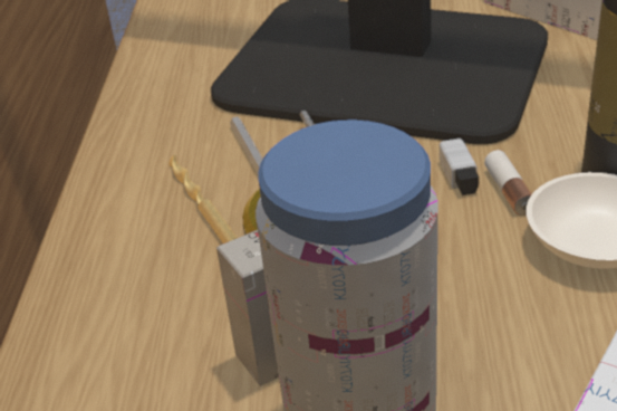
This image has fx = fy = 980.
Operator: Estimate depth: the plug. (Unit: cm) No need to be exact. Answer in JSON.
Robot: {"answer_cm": 59}
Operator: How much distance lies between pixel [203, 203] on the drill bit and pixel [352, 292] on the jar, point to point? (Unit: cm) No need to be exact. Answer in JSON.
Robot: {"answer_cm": 25}
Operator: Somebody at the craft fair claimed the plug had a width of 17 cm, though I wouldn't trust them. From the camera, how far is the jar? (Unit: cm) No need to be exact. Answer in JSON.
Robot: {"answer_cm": 36}
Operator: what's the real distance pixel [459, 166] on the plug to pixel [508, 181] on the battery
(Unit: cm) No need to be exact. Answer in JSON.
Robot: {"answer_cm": 3}
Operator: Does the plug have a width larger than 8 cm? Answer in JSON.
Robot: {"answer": false}
